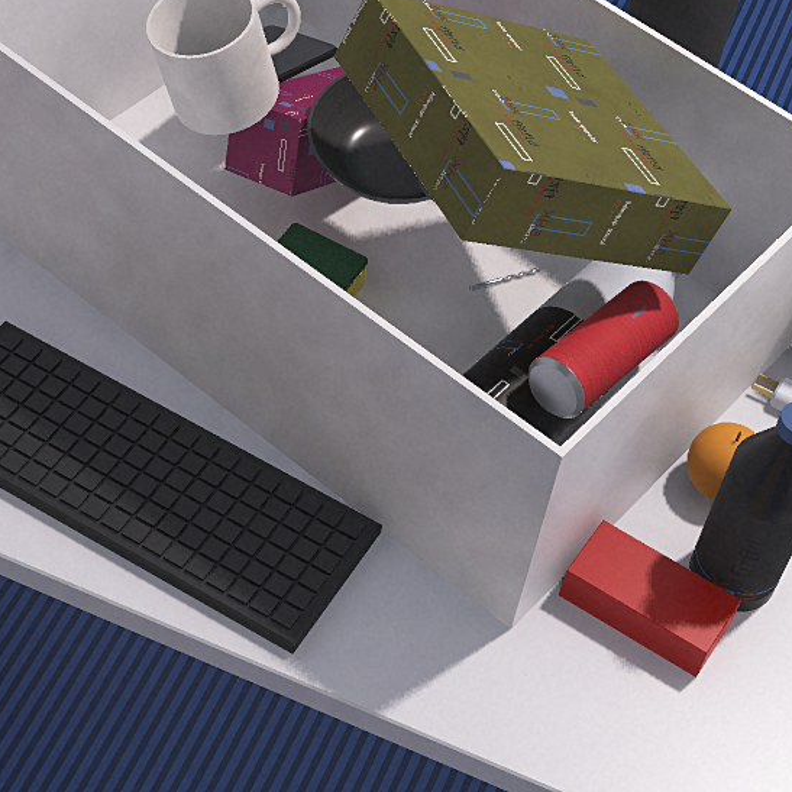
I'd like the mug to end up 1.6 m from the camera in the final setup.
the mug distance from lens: 1.52 m
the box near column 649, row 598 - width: 0.07 m
